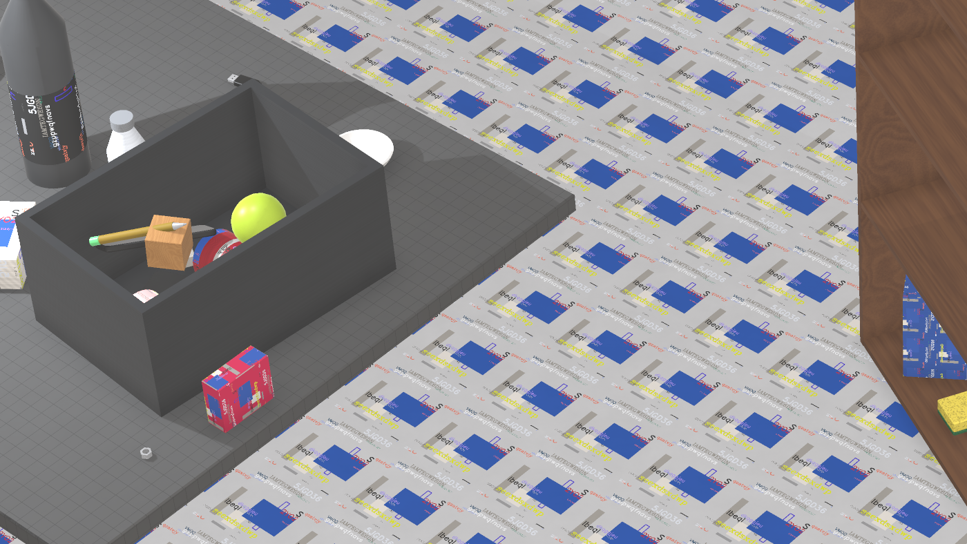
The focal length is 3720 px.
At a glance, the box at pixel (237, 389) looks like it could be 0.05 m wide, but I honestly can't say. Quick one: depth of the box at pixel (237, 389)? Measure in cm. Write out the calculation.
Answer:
Physical span ≈ 9.3 cm
Opposite edges: (206, 412), (268, 367)
Span in the image = sqrt((268 - 206)^2 + (412 - 367)^2) = 77 px
Depth = focal length * physical span / span in the image = 3720 * 9.3 / 77 = 449.3 cm
